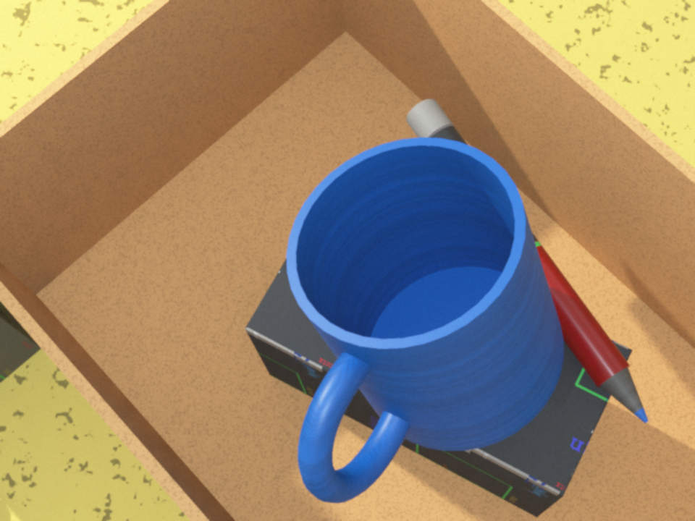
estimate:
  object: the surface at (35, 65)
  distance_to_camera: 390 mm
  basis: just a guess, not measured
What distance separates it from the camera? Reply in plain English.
It's roughly 525 mm from the lens.
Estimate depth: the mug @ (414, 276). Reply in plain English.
It's 385 mm away.
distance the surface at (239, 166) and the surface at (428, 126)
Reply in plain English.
Somewhere around 128 mm.
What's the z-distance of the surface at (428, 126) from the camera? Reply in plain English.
Depth: 399 mm.
